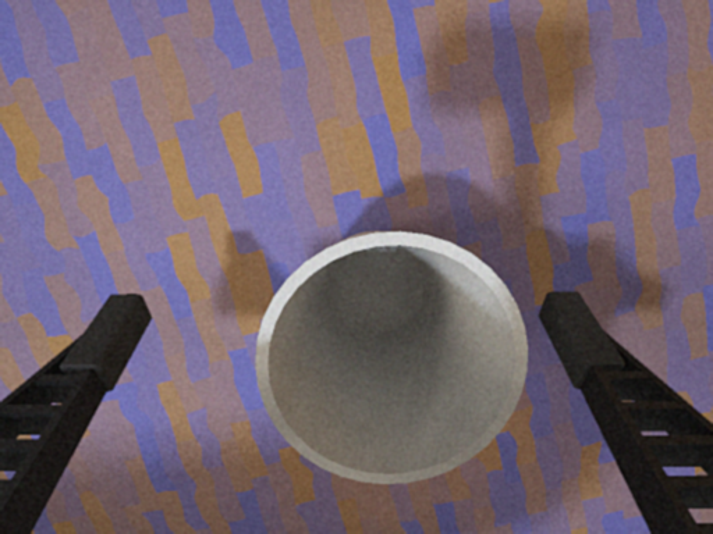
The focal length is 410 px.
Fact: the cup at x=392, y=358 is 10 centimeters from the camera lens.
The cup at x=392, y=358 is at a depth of 10 centimeters.
